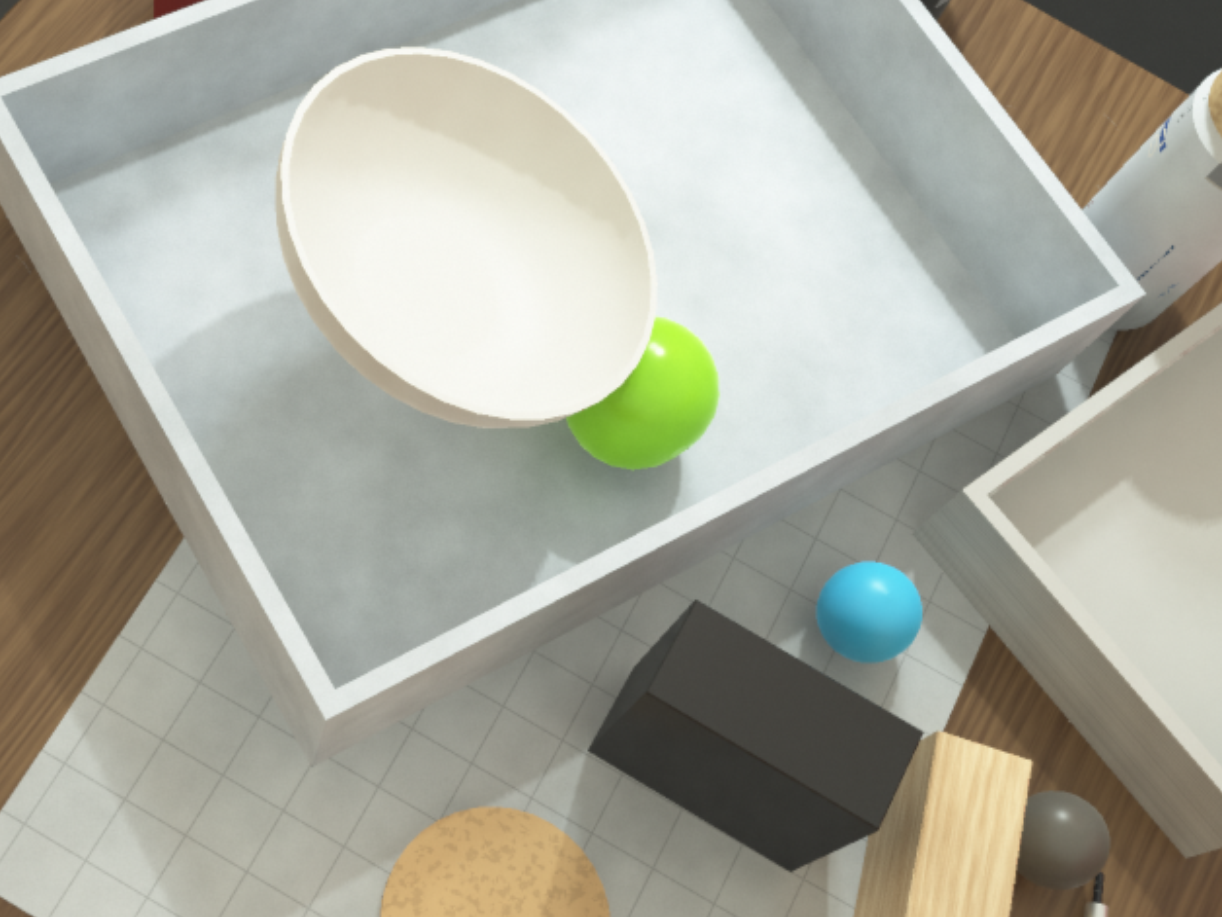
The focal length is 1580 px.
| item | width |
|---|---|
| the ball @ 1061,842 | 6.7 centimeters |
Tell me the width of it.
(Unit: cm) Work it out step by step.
Actual size ≈ 6.7 cm (your figure)
So the width is 6.7 cm.
